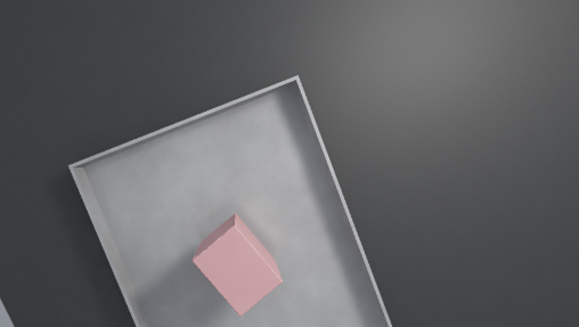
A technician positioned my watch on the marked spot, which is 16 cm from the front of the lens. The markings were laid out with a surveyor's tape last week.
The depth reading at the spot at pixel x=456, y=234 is 43 cm.
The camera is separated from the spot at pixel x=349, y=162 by 41 cm.
